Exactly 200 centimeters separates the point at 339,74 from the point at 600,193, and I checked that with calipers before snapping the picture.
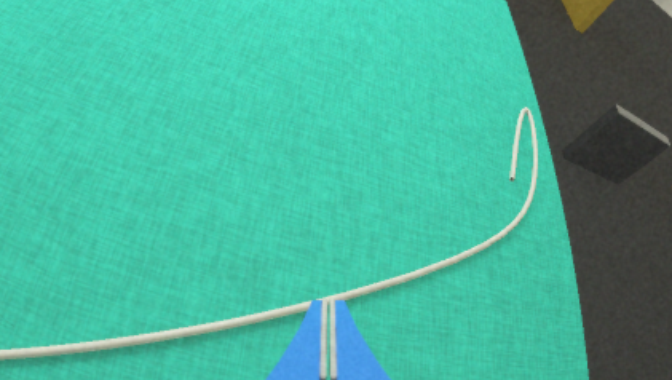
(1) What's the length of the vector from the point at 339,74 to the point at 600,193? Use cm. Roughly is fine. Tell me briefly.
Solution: 200 centimeters, going by the figure you gave.
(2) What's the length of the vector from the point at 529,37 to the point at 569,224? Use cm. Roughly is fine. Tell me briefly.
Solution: 130 centimeters
